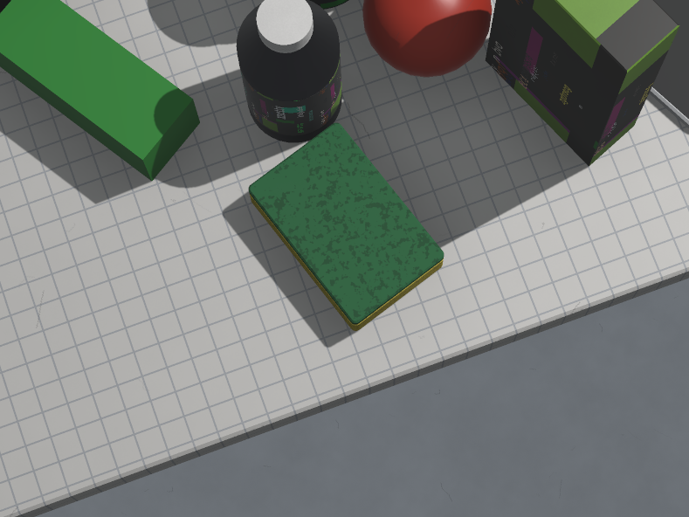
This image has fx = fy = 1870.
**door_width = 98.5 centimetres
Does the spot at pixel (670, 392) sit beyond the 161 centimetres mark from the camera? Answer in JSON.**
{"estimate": true}

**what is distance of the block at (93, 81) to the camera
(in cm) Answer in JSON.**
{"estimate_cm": 108.5}

